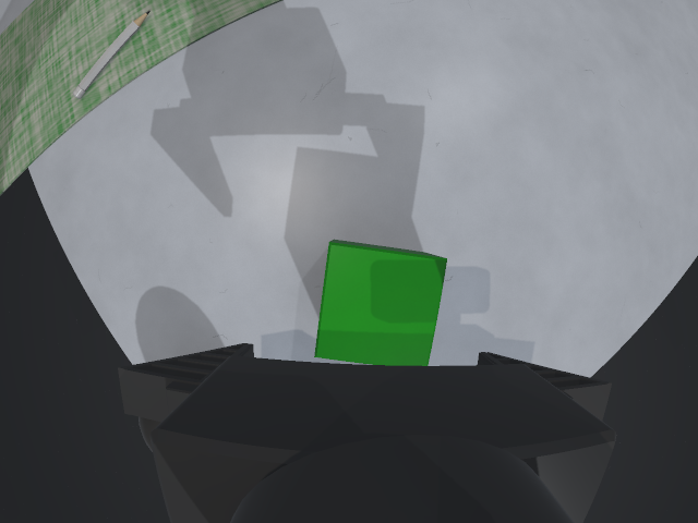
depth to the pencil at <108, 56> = 7.8 in.
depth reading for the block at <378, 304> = 6.5 in.
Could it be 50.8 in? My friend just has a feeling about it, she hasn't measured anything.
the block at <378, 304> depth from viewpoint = 6.5 in.
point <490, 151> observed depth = 8.4 in.
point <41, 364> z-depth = 47.4 in.
